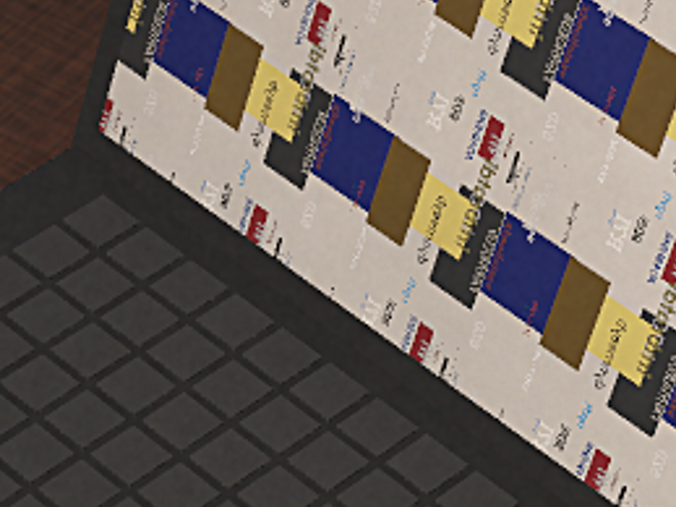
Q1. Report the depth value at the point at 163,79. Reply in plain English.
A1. Maybe 1.042m.

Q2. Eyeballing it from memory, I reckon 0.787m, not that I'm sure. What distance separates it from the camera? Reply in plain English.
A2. I'd estimate 1.042m.

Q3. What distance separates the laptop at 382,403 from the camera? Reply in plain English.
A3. Close to 0.995m.

